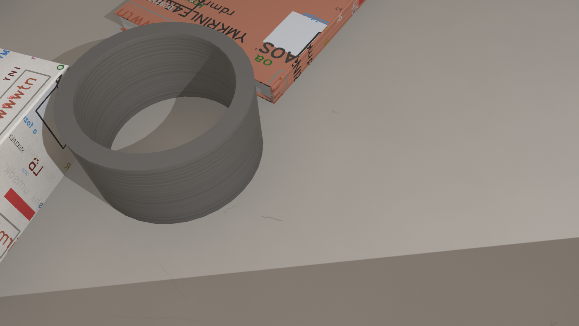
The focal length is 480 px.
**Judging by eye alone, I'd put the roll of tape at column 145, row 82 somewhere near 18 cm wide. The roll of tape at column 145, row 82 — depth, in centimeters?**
Somewhere near 27 cm.

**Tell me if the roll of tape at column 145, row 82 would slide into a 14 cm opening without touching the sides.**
Yes

